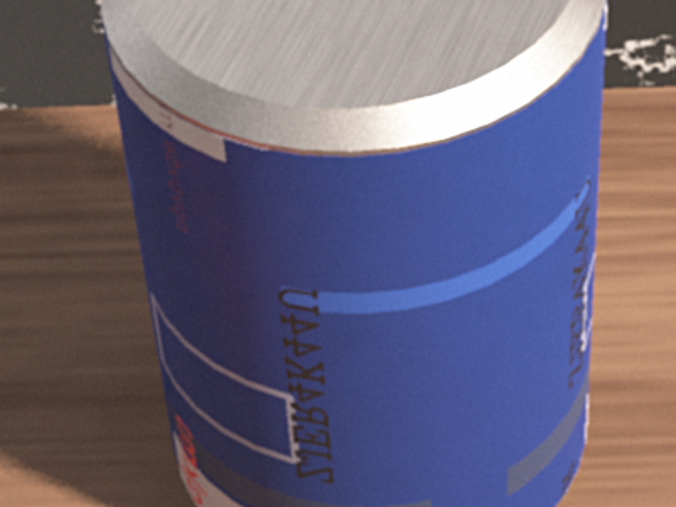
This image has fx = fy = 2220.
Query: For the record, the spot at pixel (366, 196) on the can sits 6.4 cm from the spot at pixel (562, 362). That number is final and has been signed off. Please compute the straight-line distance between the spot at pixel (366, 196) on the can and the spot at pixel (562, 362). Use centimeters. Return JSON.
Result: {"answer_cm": 6.4}
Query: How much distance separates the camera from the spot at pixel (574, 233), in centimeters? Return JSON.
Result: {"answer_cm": 33.4}
